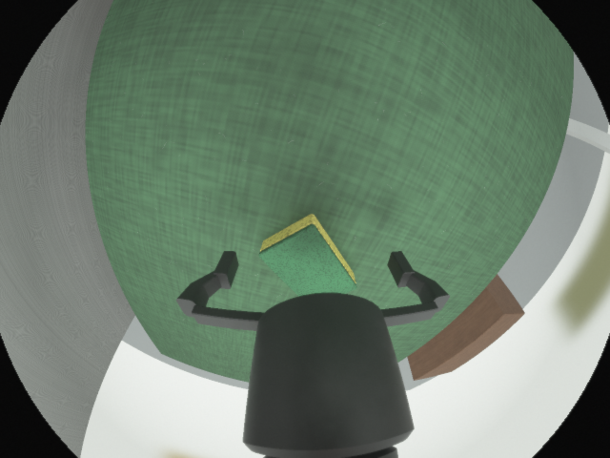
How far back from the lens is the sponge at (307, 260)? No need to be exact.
About 7 inches
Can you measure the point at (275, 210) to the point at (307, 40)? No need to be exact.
About 6 inches
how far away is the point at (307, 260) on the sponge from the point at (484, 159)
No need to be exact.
About 9 inches
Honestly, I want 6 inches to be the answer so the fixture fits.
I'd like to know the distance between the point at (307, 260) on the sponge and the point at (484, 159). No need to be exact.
About 9 inches
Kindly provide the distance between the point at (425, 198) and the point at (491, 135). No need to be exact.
About 4 inches
